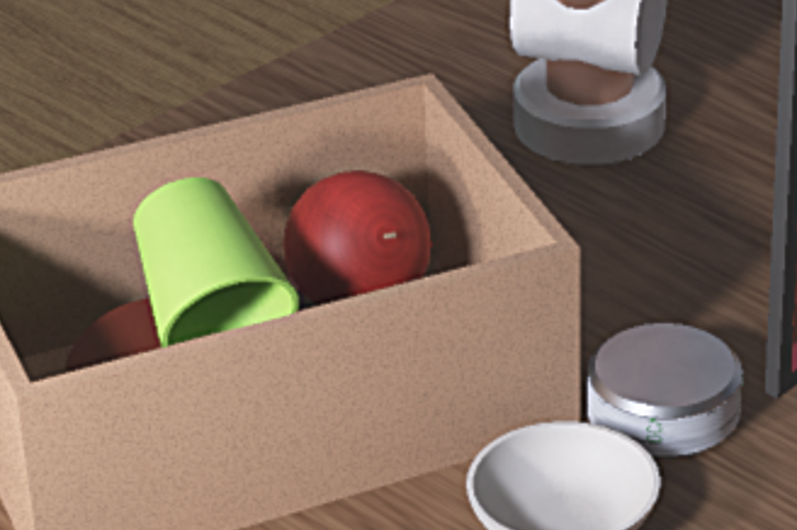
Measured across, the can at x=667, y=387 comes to 8 centimeters.
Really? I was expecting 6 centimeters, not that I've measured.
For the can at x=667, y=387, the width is 8 centimeters.
